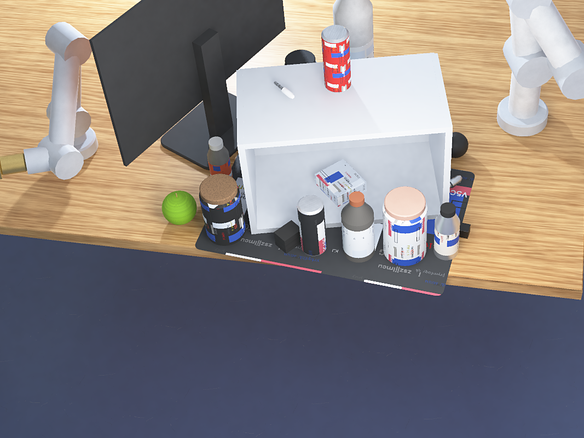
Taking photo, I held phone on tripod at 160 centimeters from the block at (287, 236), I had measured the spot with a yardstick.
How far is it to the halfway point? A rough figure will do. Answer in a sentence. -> That would be 80 centimeters.
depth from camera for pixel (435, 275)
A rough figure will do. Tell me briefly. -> Depth: 157 centimeters.
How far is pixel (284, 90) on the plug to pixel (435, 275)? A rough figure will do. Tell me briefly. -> Straight line: 35 centimeters.
